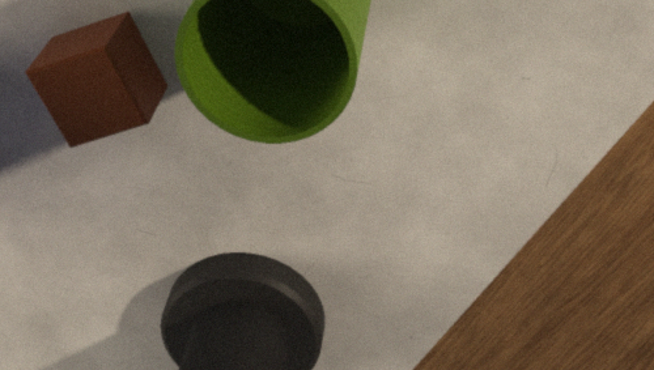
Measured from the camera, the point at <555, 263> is 1.493 m away.
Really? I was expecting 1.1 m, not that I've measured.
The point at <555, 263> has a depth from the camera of 1.493 m.
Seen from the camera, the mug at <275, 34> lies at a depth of 0.507 m.
